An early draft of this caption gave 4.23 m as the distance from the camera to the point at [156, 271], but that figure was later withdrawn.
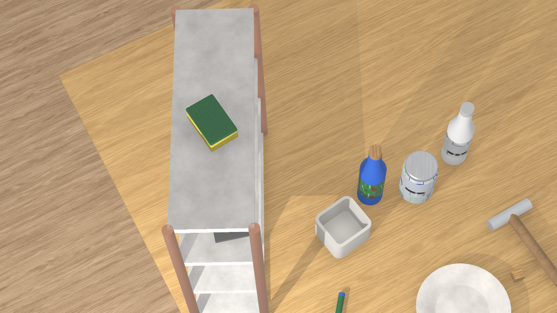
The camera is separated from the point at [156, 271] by 3.1 m.
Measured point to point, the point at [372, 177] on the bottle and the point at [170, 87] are 0.59 m apart.
